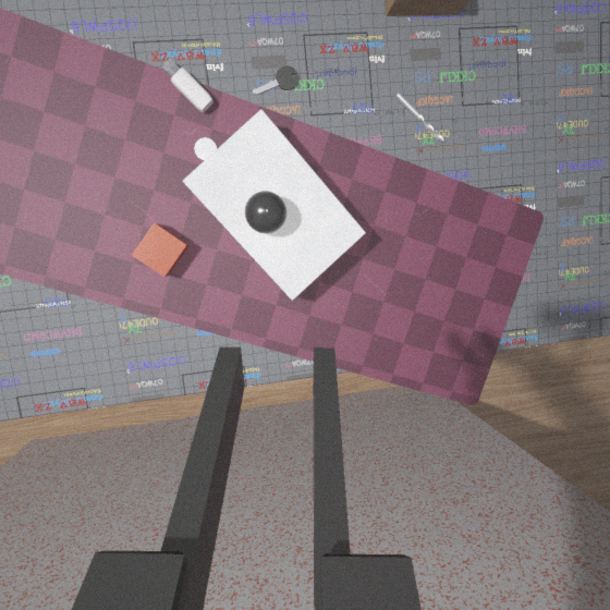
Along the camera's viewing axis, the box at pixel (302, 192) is 0.416 meters out.
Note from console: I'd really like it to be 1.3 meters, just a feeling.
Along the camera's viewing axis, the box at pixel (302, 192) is 0.416 meters out.
